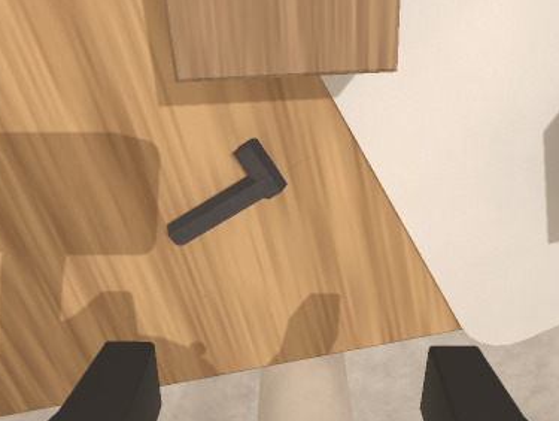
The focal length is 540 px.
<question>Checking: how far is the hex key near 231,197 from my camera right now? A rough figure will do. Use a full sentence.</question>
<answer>Measured from the camera, the hex key near 231,197 is 15 centimetres away.</answer>
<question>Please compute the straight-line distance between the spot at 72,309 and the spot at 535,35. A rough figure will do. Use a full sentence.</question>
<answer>A string stretched from the spot at 72,309 to the spot at 535,35 would measure 16 centimetres.</answer>
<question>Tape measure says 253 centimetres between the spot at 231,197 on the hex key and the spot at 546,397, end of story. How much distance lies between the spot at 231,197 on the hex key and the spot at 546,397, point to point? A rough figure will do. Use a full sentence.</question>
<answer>The vector from the spot at 231,197 on the hex key to the spot at 546,397 has a length of 253 centimetres.</answer>
